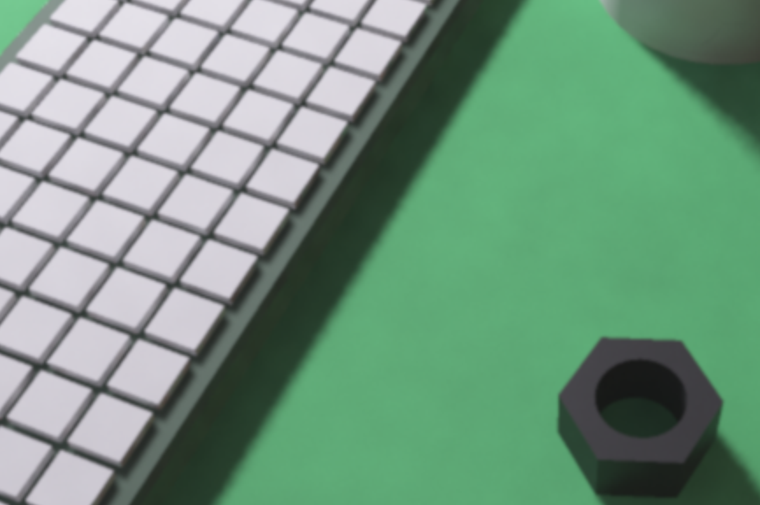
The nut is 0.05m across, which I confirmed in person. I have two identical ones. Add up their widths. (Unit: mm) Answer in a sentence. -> Going by the figure you gave, it's 100 mm.
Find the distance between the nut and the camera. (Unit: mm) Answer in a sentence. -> It's 454 mm away.
